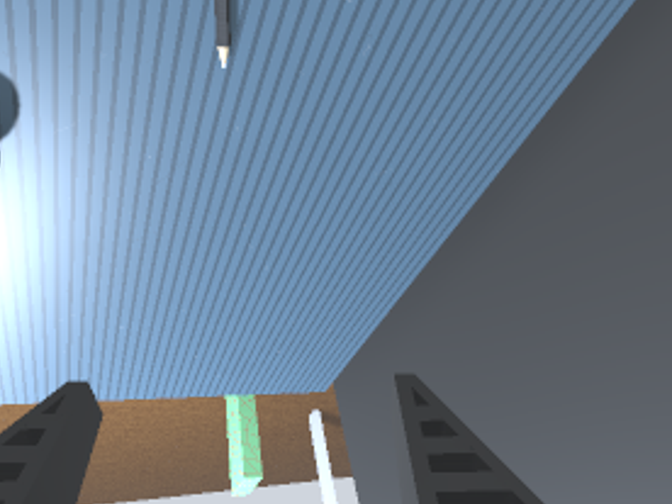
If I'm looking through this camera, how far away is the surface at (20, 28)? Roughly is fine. 12 inches
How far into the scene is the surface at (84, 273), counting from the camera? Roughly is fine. 20 inches
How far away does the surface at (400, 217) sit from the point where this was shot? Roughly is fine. 22 inches
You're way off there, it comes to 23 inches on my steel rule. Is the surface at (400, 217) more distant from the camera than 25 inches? no
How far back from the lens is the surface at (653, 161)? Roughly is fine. 17 inches
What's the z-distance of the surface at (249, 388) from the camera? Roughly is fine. 34 inches
